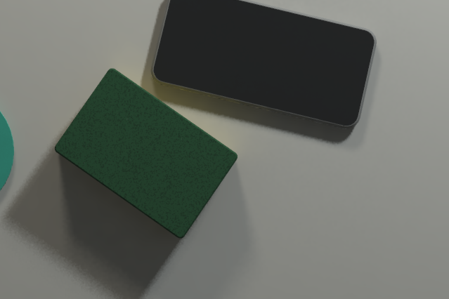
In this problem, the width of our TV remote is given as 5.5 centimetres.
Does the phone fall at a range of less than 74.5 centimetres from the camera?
No.

